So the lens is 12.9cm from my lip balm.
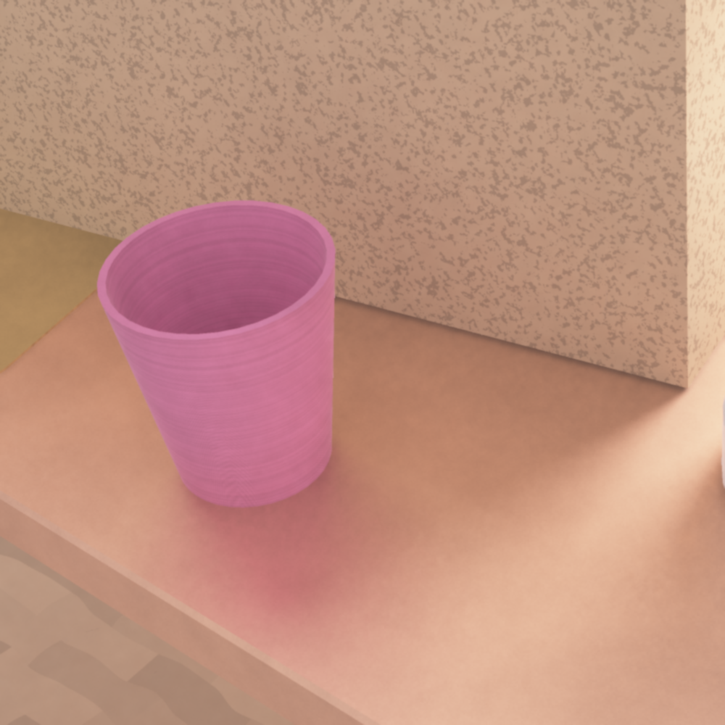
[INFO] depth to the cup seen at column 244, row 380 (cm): 59
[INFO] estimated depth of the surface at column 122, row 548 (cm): 62.8
